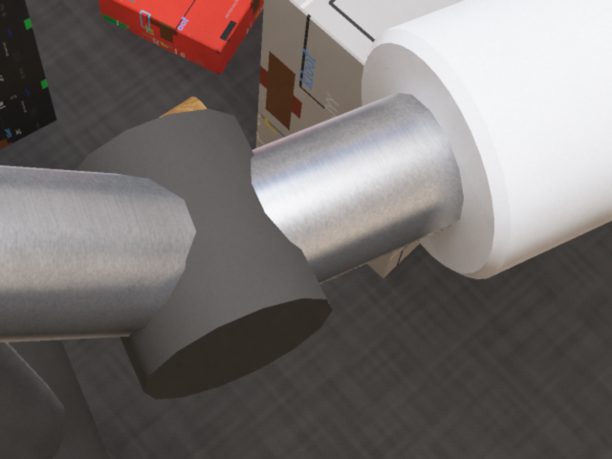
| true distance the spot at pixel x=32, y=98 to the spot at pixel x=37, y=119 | 22 millimeters |
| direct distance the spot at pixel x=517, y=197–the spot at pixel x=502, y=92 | 27 millimeters |
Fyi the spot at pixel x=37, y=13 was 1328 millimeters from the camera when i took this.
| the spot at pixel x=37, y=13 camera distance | 1328 millimeters |
